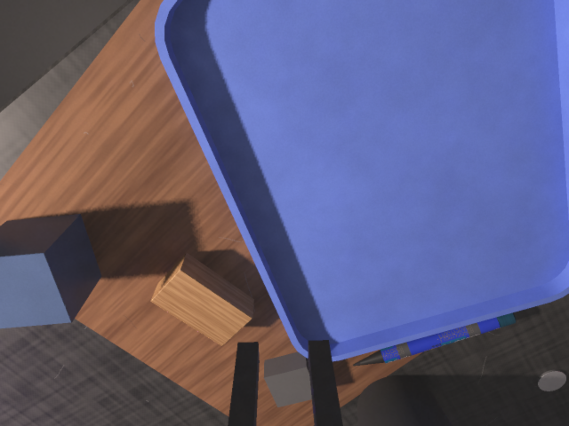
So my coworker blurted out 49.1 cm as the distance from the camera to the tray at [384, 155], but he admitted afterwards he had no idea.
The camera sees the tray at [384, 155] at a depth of 26.4 cm.
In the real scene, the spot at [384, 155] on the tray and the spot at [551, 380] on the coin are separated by 25.6 cm, point to point.
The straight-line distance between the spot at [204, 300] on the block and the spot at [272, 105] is 13.7 cm.
